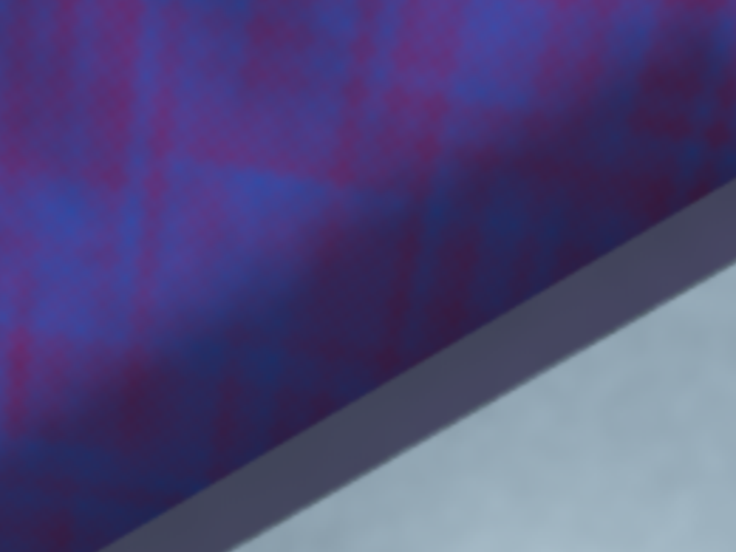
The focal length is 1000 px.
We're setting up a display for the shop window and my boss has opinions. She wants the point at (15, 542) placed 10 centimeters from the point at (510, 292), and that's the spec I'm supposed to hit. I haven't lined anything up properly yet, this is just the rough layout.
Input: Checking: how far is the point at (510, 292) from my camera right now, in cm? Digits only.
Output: 15.3
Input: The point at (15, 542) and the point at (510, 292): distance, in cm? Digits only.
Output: 8.9
